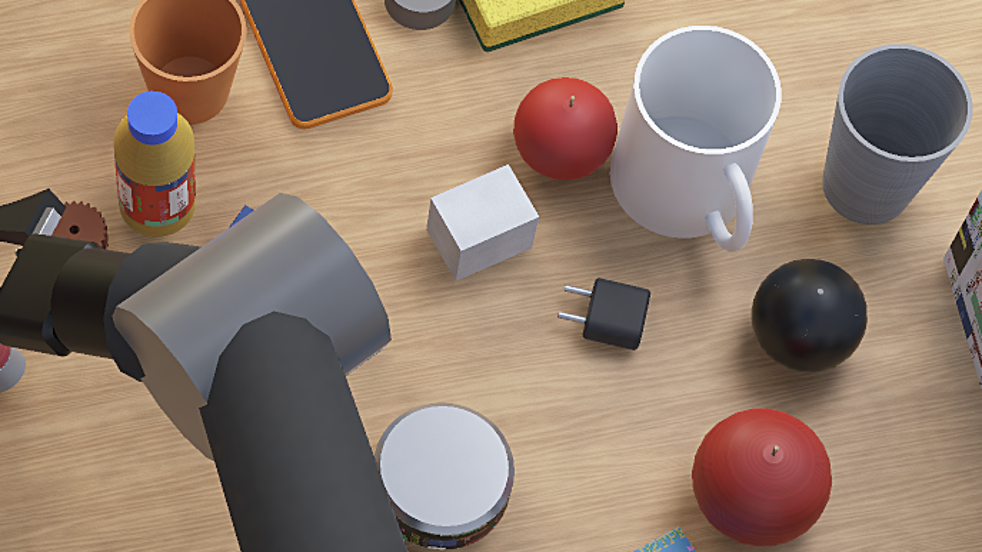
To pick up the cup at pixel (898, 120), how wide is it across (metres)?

0.12 m

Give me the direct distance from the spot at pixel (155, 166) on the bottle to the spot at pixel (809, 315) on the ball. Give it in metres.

0.41 m

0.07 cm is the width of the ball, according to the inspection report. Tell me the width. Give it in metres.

0.07 cm can't be right. It looks like about 0.07 m.

